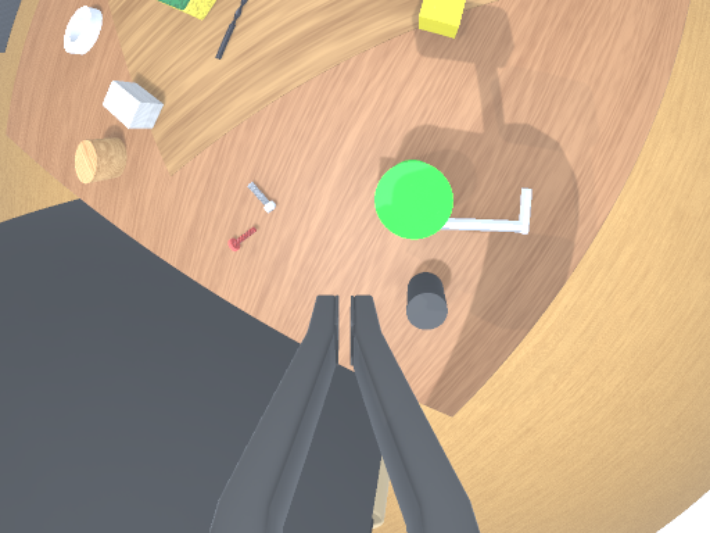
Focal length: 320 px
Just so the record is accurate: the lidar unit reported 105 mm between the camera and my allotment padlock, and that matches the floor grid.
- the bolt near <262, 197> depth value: 249 mm
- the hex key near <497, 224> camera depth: 224 mm
